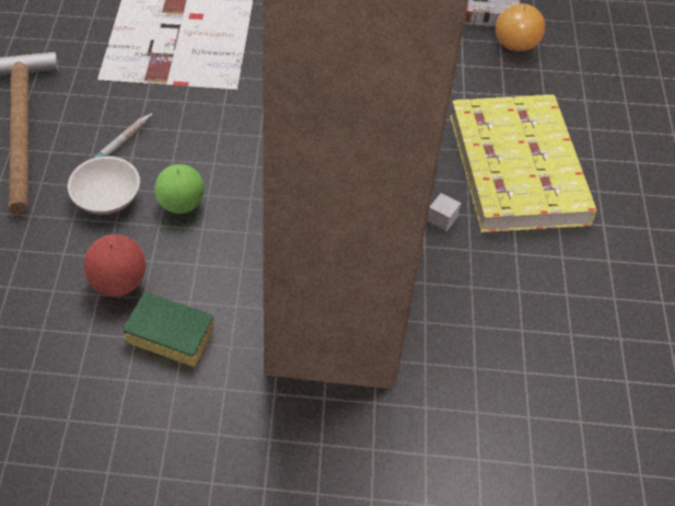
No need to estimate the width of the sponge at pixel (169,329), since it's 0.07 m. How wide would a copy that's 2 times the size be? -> 0.14 m
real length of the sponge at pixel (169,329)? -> approximately 0.1 m
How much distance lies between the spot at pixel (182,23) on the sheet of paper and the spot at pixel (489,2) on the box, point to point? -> approximately 0.52 m
